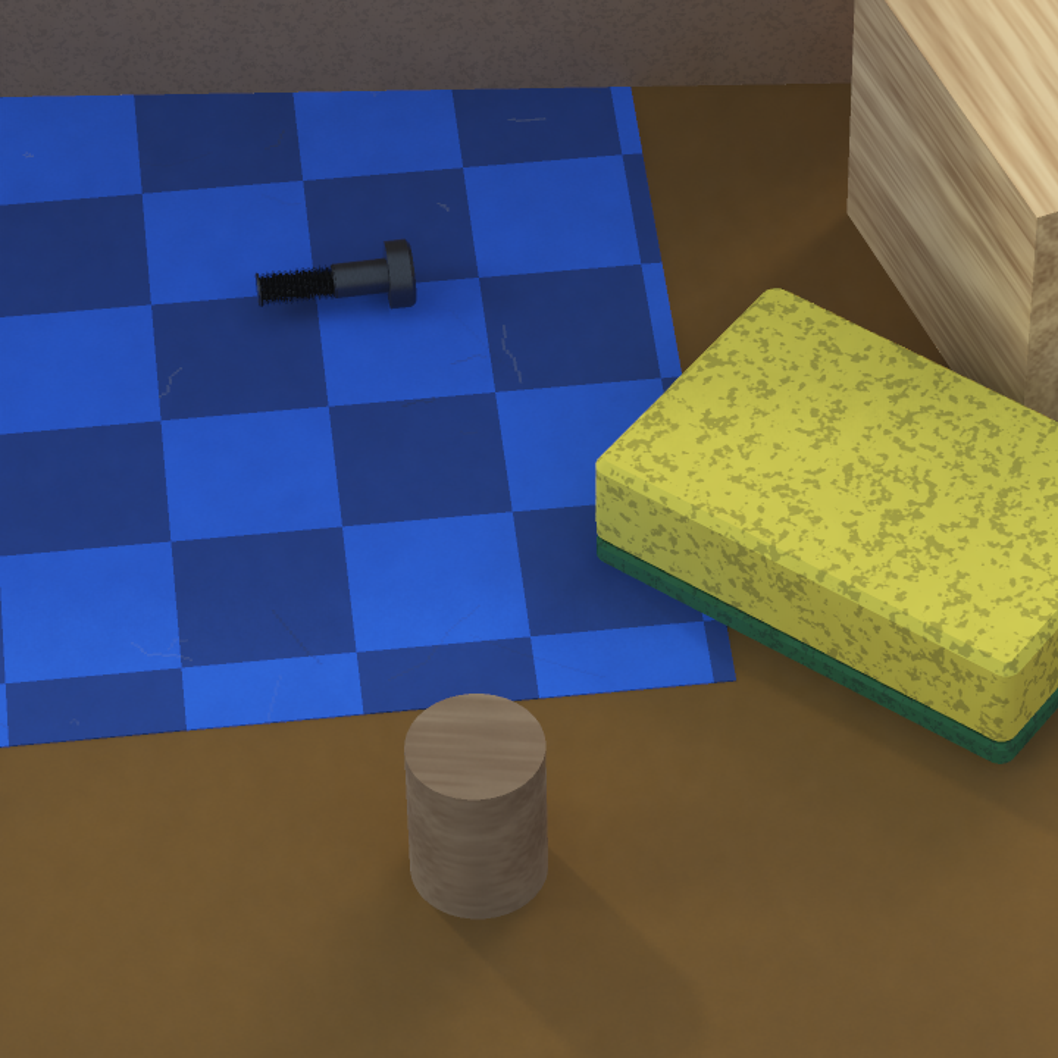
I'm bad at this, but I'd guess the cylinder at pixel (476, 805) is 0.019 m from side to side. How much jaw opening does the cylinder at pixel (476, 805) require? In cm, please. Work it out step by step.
Distance from the camera ≈ 107.0 cm
Edges: (407, 807), (545, 804)
Size in the image = √((545 − 407)² + (807 − 804)²) = 138 px
Focal length ≈ 5420 px
True size = distance from the camera × size in the image / focal length = 107.0 × 138 / 5420 = 2.7 cm
